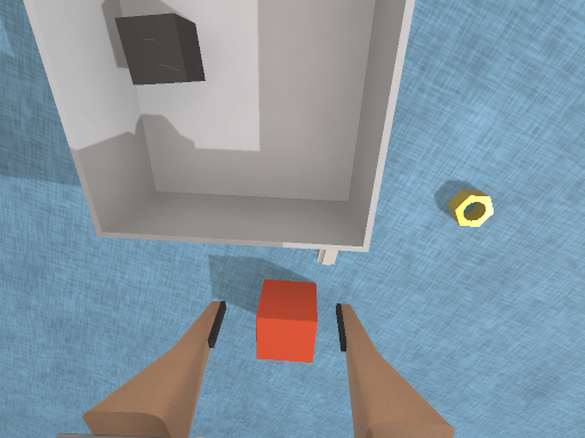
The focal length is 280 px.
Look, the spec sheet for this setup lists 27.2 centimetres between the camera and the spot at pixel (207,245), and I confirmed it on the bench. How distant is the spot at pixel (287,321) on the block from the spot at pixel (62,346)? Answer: 30.6 centimetres
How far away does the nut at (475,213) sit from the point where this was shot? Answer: 23.7 centimetres
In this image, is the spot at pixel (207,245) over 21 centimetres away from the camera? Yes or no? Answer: Yes
